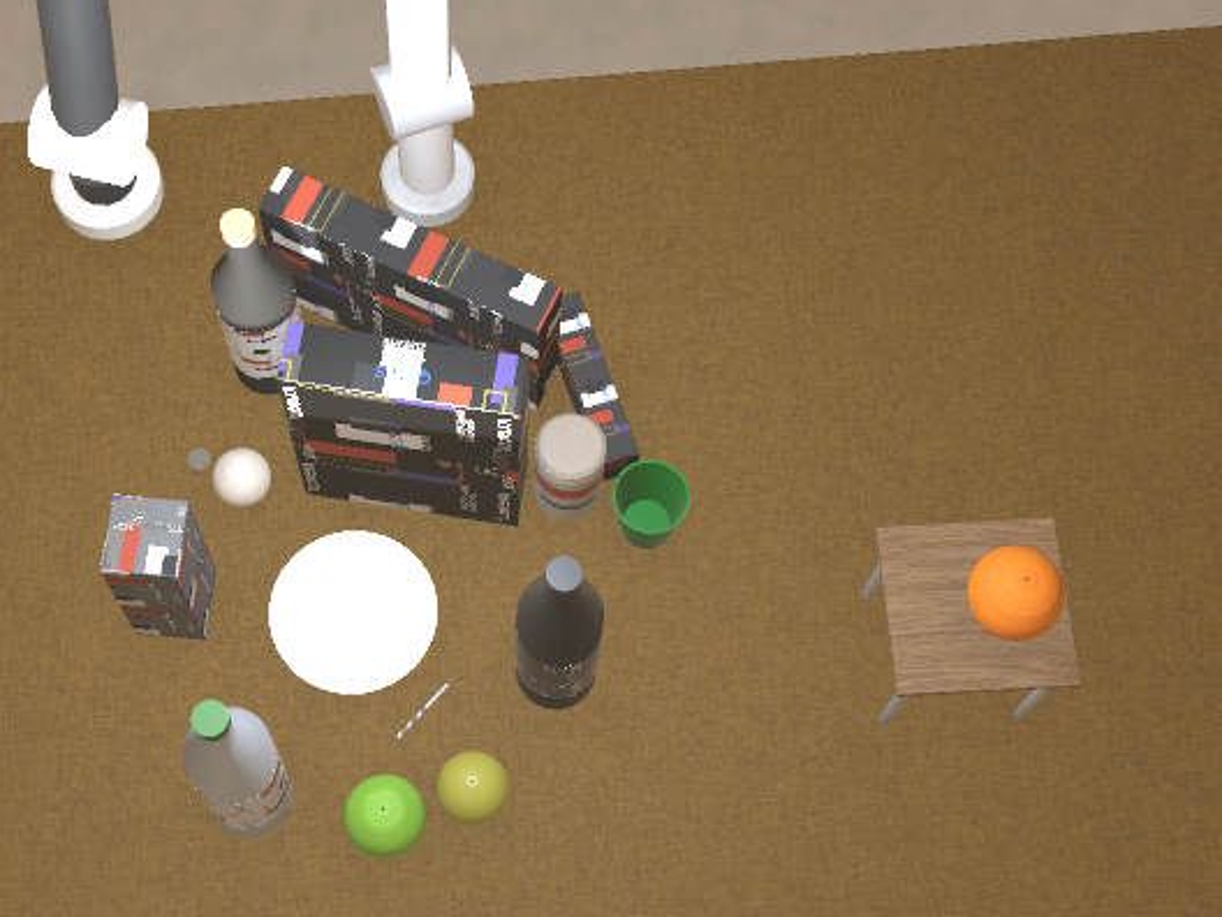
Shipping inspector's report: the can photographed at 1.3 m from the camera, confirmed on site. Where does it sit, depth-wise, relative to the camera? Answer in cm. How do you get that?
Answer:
Depth = 130.0 cm, as given
Answer: 130.0 cm
